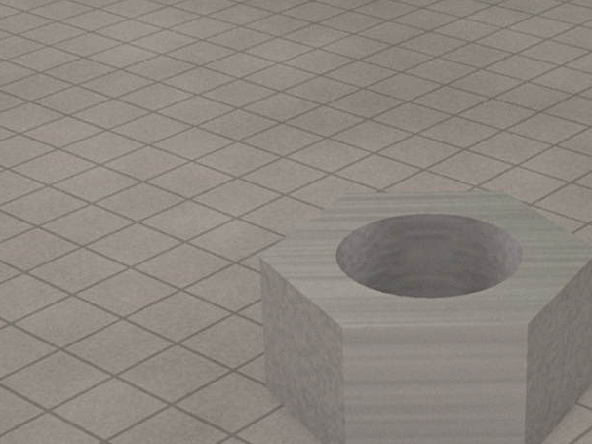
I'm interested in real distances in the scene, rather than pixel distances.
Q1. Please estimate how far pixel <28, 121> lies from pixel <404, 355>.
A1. 14 cm

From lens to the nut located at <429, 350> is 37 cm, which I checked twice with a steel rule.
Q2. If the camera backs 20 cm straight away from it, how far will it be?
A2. 57 cm

